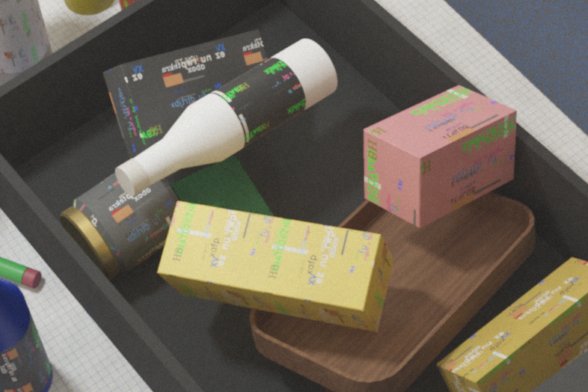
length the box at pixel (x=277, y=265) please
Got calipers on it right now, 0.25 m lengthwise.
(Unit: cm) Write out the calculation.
Actual size ≈ 25.0 cm, as given
No estimate is needed, so the answer is 25.0 cm.
